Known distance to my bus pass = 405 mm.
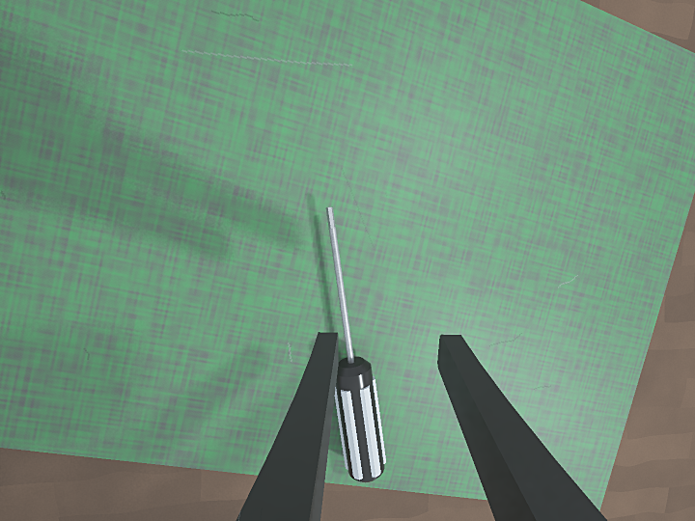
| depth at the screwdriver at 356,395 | 150 mm |
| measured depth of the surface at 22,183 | 137 mm |
